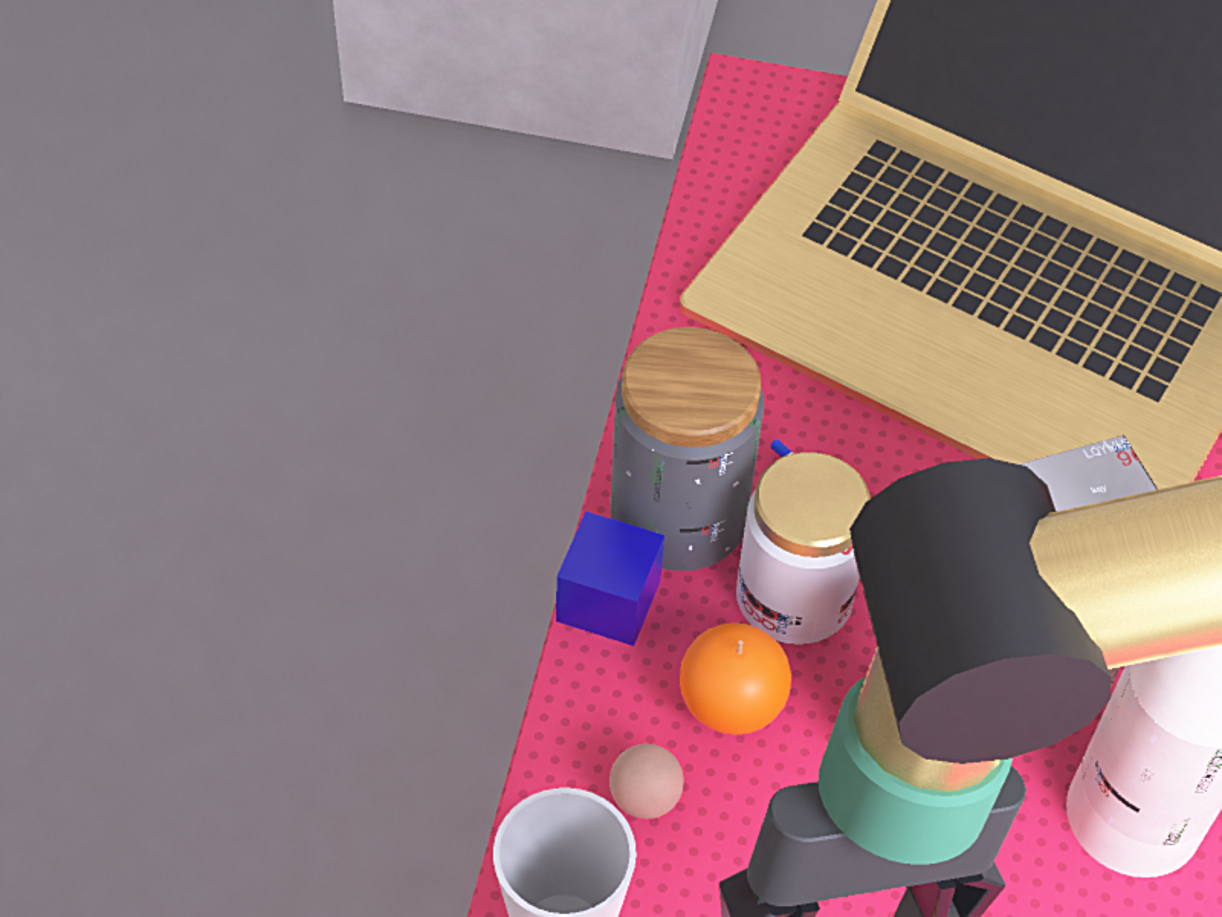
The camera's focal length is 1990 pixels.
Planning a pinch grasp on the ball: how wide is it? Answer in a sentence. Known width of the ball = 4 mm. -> About 4 cm, going by the photo. Is 4 mm a typo?
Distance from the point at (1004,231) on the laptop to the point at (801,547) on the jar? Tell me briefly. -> Estimated: 37.6 cm.
